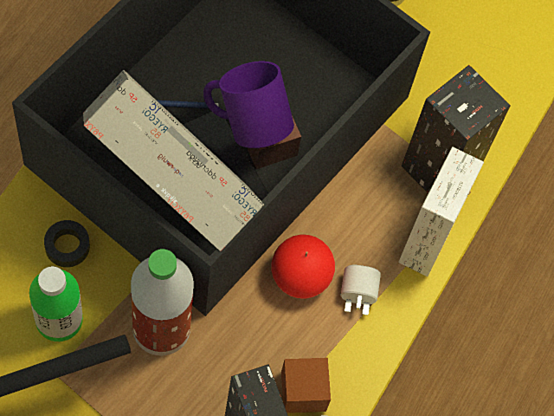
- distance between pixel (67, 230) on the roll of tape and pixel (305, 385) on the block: 0.4 metres
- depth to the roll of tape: 1.8 metres
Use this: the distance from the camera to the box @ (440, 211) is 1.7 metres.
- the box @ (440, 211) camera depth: 1.7 metres
